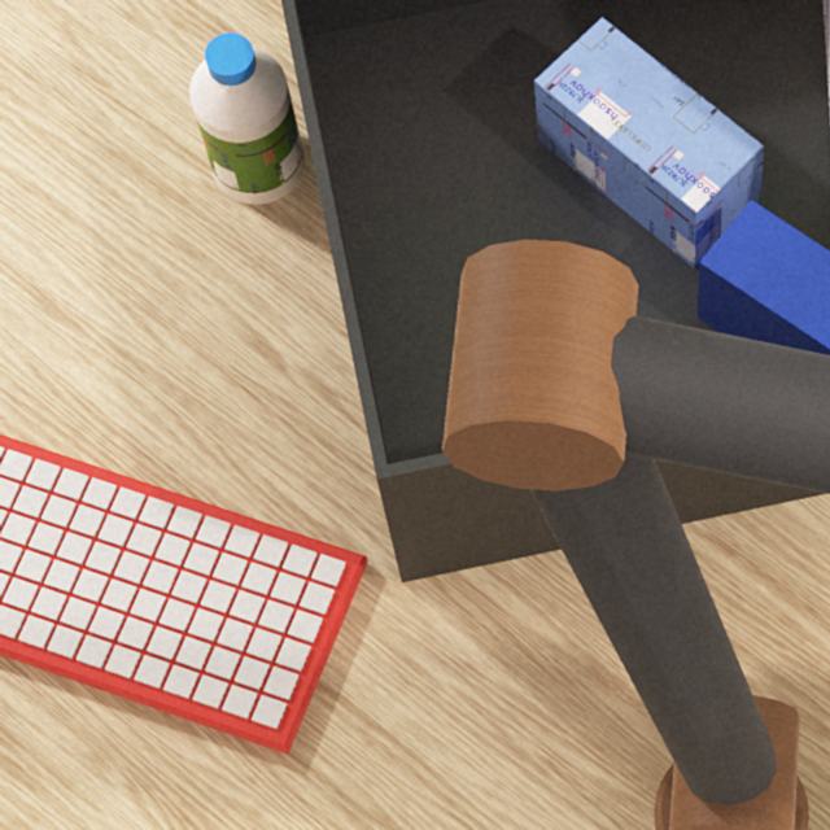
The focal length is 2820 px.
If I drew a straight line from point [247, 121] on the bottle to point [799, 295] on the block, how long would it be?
The distance is about 36 cm.
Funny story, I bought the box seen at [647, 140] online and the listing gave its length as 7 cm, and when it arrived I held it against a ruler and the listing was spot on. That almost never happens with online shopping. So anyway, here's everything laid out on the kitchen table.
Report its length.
From what you told me, 7 cm.
